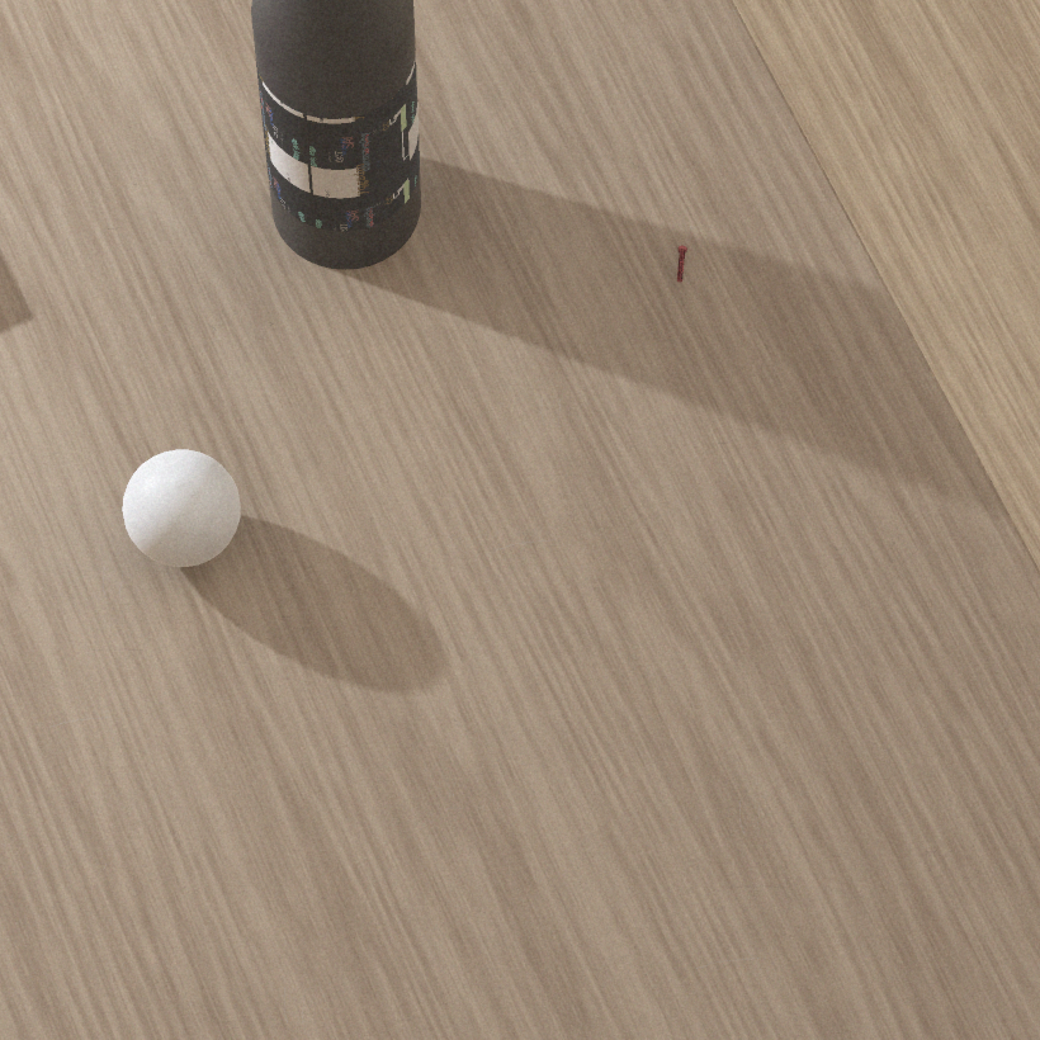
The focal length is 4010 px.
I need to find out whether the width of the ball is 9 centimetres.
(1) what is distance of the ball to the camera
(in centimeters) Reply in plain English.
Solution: Approximately 190 centimetres.
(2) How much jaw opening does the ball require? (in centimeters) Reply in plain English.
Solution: I'd say 6 centimetres.
